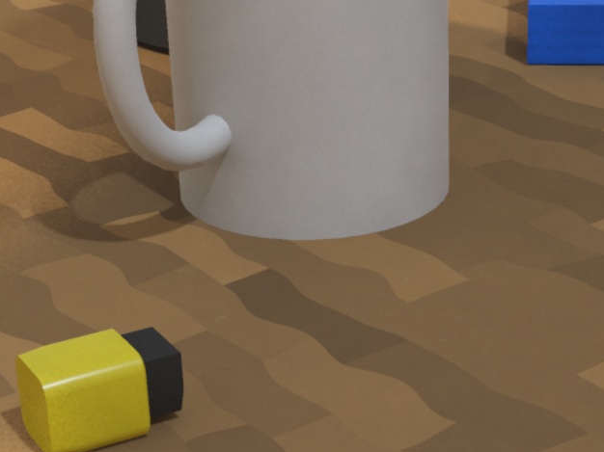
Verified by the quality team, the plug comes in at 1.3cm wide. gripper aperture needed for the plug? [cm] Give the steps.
Actual span ≈ 1.3 cm (from the question)
Answer: 1.3 cm
